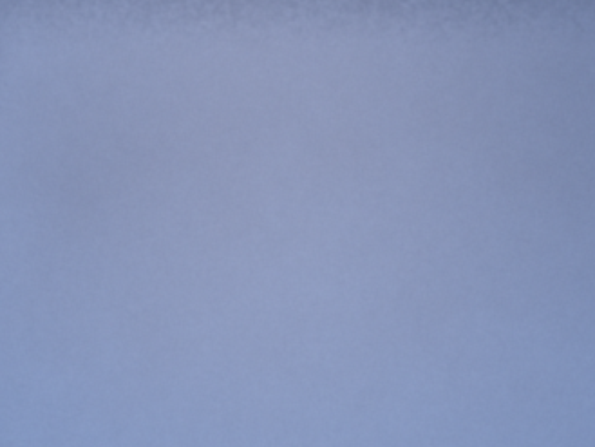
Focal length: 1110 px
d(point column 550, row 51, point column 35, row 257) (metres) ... 0.06
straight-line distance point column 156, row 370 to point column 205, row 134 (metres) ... 0.03
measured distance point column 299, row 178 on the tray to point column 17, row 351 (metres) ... 0.04
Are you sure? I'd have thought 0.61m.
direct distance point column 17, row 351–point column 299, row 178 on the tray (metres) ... 0.04
